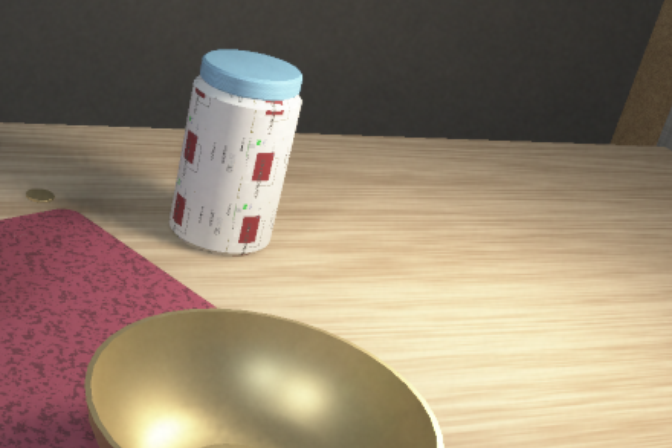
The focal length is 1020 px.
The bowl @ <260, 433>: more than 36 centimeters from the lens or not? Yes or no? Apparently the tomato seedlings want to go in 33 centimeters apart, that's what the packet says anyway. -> yes
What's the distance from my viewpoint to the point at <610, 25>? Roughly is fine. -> about 134 centimeters
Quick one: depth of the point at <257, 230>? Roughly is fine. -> about 77 centimeters
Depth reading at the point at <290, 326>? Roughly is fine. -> about 58 centimeters
